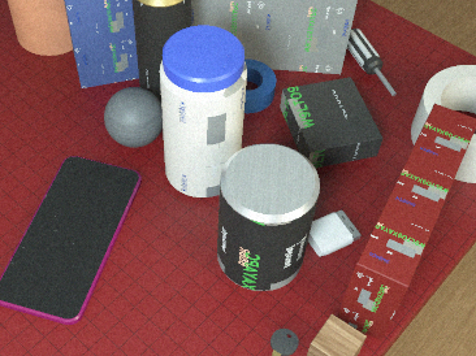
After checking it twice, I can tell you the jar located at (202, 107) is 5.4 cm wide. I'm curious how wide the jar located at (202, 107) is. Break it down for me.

Actual size = 5.4 cm (as stated)
Answer: 5.4 cm
